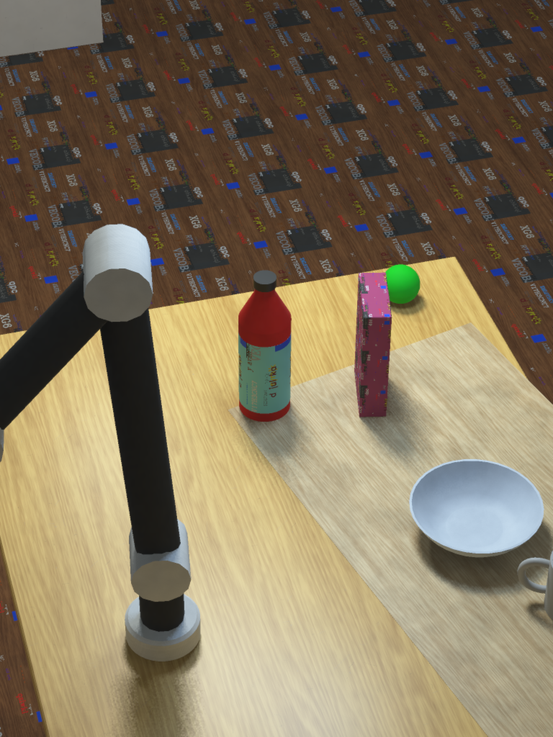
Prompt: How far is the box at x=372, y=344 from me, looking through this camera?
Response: Depth: 8.1 feet.

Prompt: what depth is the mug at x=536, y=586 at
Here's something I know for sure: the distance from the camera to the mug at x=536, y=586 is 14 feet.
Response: The stated value is 14 feet.

